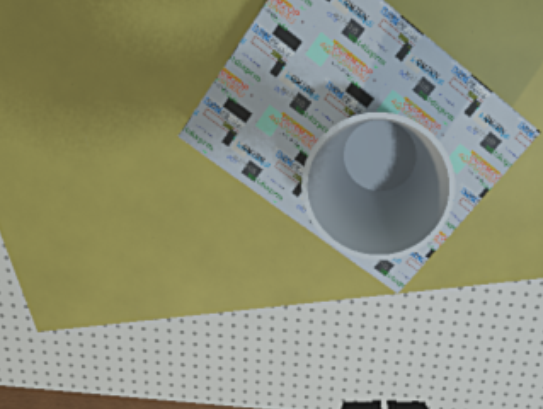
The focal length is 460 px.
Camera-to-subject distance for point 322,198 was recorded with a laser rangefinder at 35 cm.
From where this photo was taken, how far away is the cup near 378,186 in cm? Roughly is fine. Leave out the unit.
42

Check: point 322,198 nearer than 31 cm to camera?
No.

